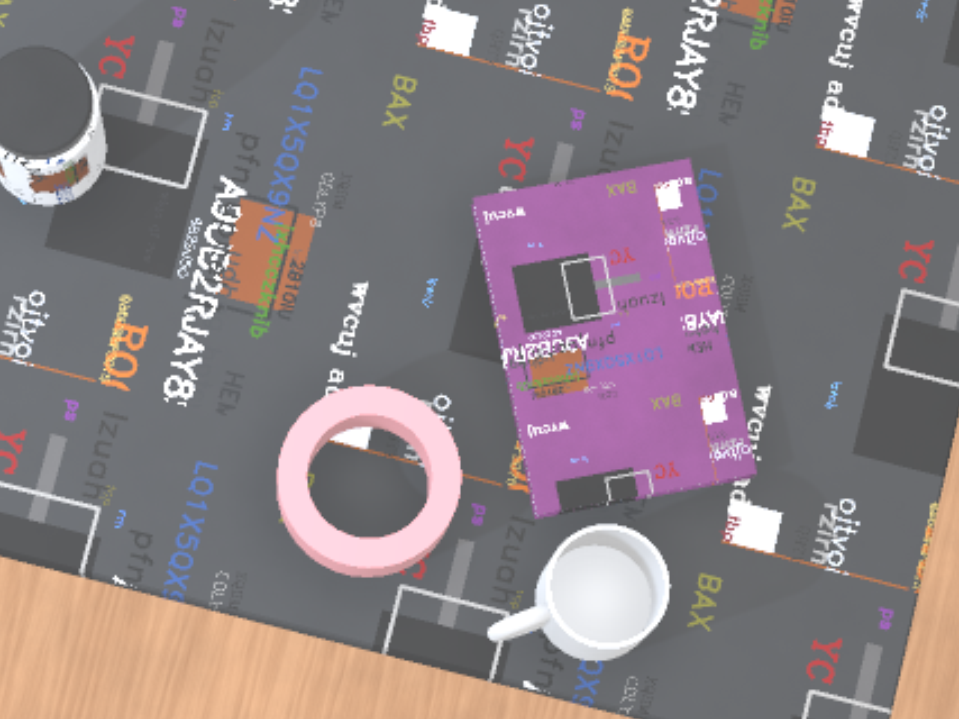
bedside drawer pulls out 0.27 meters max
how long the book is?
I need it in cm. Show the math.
Depth ≈ 216.5 cm
Edges: (581, 178), (645, 497)
Apparent span = √((645 − 581)² + (497 − 178)²) = 325 px
Focal length ≈ 3490 px
Real span = depth × apparent span ÷ focal length = 216.5 × 325 ÷ 3490 = 20.2 cm
